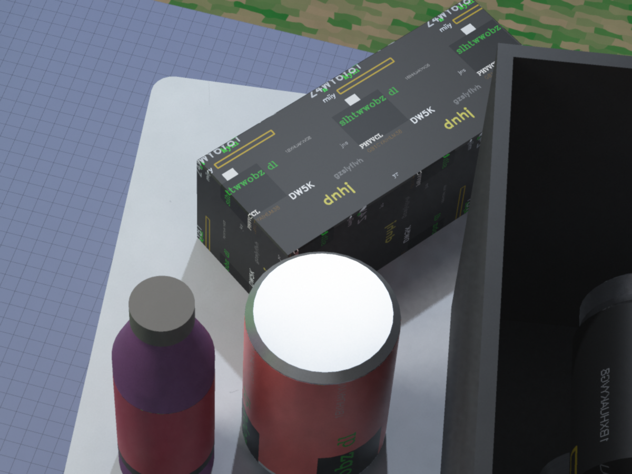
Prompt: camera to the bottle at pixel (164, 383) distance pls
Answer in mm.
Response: 976 mm.

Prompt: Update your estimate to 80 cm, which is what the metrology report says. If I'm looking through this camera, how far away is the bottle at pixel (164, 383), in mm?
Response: 800 mm.

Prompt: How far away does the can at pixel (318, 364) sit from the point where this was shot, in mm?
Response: 806 mm.

